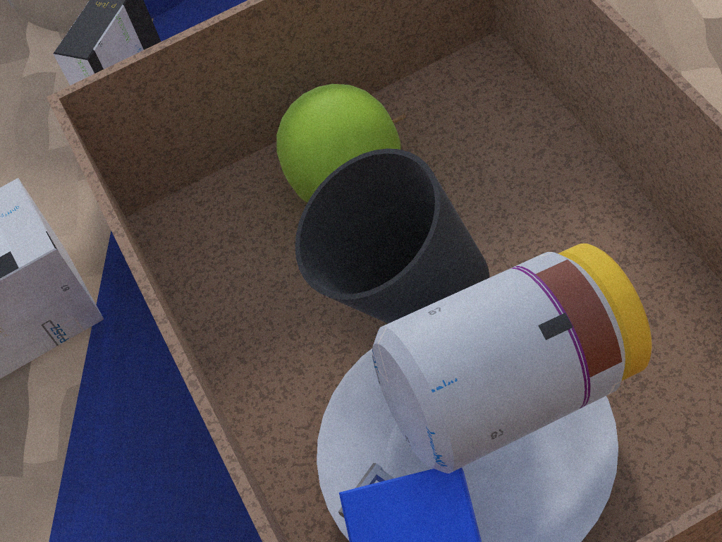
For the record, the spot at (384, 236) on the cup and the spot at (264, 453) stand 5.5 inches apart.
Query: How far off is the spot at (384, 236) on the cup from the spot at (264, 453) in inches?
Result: 5.5
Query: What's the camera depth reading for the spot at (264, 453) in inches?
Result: 25.2
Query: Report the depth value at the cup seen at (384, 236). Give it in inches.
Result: 25.3
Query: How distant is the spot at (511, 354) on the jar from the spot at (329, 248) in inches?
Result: 5.9
